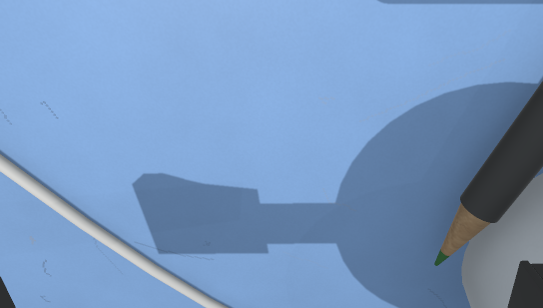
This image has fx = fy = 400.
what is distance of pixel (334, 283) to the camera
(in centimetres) Approximately 16.1cm.
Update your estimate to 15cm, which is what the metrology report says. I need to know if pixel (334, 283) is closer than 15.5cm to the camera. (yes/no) Yes.
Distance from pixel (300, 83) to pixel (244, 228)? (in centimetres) I get 5.7cm.
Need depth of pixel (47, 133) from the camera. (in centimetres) Depth: 12.7cm.
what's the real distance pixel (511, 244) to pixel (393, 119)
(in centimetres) It comes to 5.2cm.
